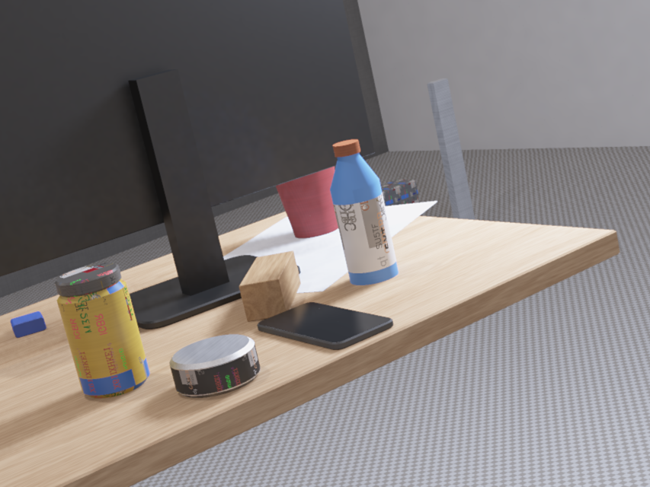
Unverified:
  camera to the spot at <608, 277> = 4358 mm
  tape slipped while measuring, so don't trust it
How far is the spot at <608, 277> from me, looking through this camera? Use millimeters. 3465 mm
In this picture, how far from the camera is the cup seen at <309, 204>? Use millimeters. 1723 mm
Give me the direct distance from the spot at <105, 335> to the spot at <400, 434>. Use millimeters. 1564 mm
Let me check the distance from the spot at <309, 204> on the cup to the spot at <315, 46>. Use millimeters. 224 mm
